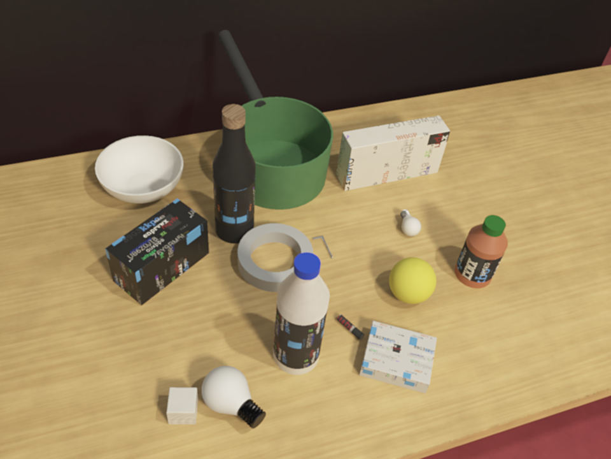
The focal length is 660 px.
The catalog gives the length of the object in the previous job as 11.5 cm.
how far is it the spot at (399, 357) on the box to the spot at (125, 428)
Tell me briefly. Straight line: 35.7 cm.
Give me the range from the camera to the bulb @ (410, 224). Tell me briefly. Around 102.8 cm.
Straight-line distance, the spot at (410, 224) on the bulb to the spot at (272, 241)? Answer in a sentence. It's about 21.6 cm.
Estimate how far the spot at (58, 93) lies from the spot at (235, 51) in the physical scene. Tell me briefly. About 35.5 cm.
